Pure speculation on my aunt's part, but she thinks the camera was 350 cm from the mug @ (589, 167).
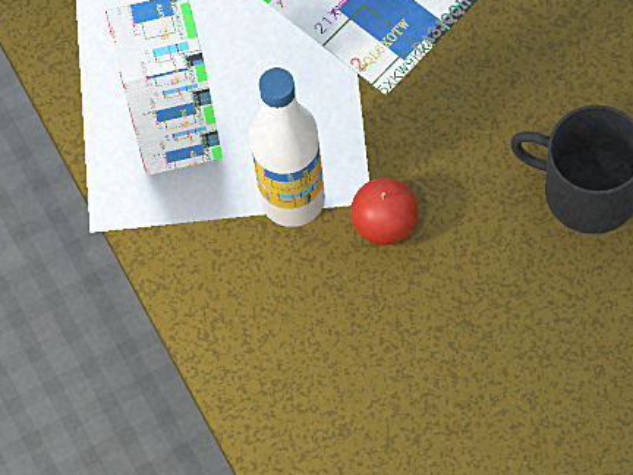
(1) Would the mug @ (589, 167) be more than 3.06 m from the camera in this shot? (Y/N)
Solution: N
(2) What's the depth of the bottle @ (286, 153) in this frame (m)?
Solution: roughly 2.29 m
